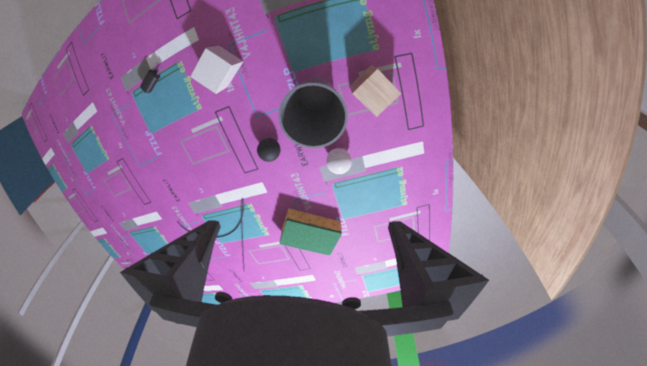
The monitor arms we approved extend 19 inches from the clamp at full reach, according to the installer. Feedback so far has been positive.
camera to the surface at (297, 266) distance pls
It's about 23.6 inches away.
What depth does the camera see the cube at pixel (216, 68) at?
Roughly 11.7 inches.
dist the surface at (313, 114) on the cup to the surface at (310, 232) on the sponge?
It's about 9.1 inches.
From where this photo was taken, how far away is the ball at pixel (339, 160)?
Around 15.3 inches.
